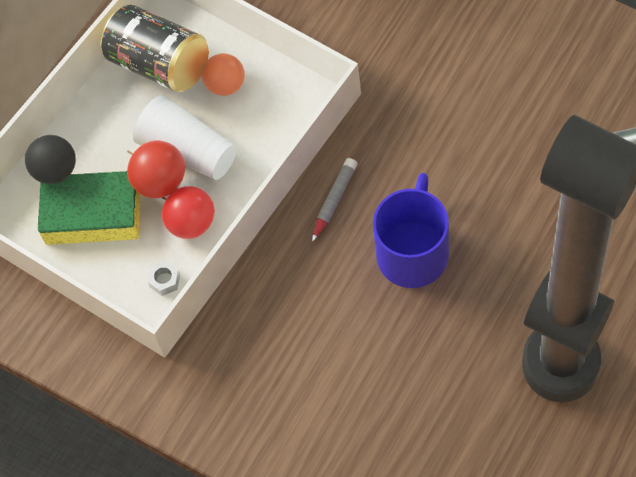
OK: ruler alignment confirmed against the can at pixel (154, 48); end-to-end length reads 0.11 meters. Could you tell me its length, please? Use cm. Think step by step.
Physical span = 11.0 cm, as given
No estimate is needed, so the answer is 11.0 cm.
